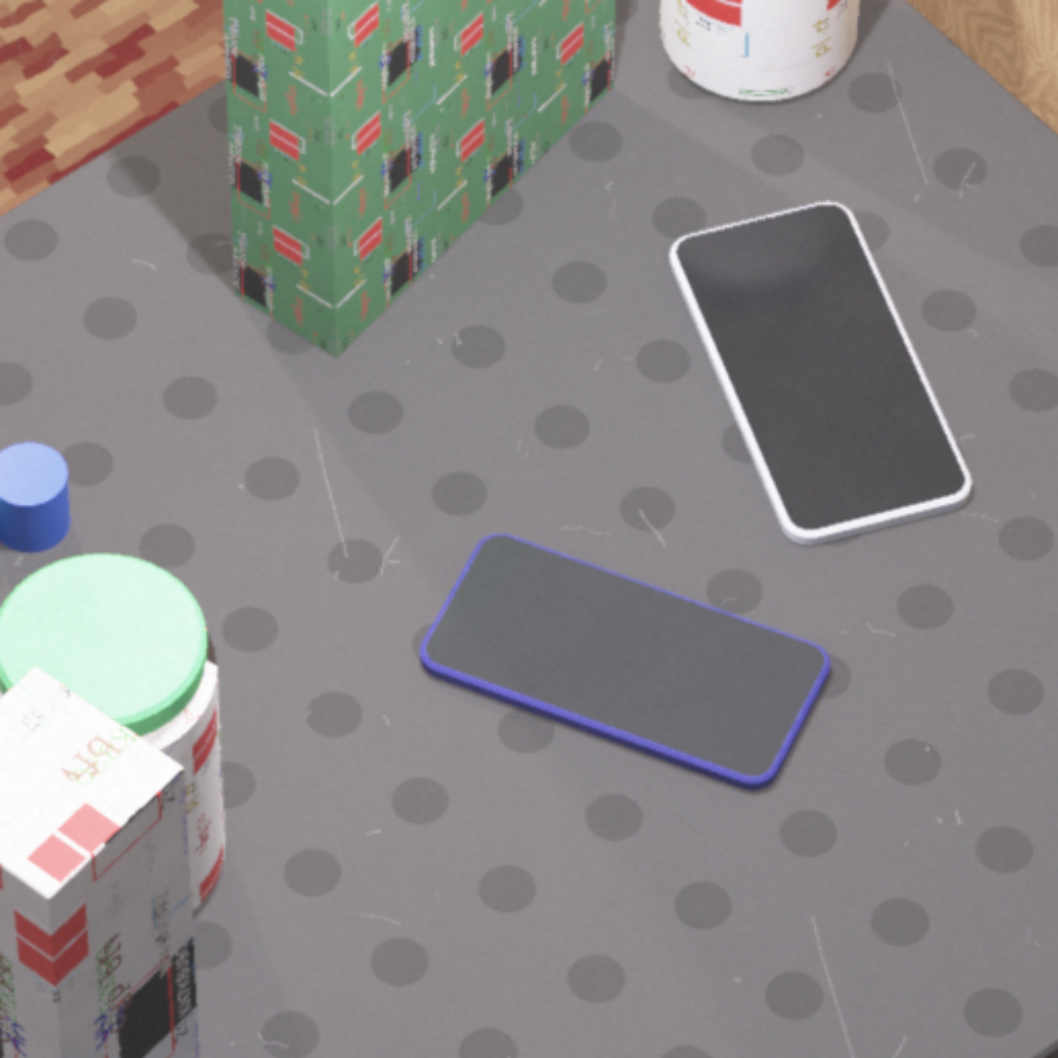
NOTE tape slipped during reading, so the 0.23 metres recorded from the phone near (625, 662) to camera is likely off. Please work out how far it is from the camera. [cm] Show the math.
Real span ≈ 15.0 cm
Opposite edges: (448, 596), (804, 725)
Span in the image = √((804 - 448)² + (725 - 596)²) = 379 px
Focal length ≈ 7790 px
Distance = focal length · real span / span in the image = 7790 · 15.0 / 379 = 308.3 cm
